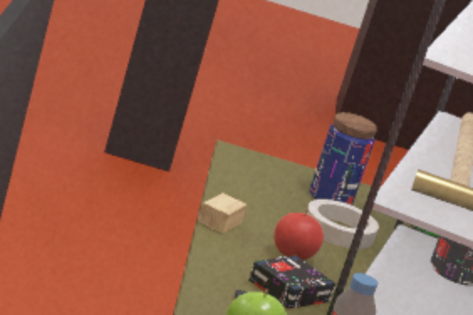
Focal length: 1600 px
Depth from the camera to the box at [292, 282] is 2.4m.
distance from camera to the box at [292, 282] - 2.4m
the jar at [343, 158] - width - 0.08m
